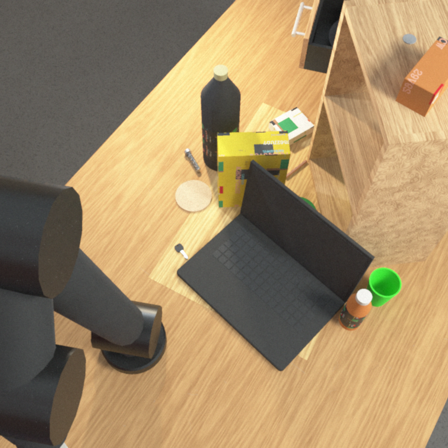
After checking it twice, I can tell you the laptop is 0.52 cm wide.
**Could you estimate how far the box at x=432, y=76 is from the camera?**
87.6 cm

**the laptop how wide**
Roughly 31.9 cm. The 0.52 cm figure must have the wrong number or unit.

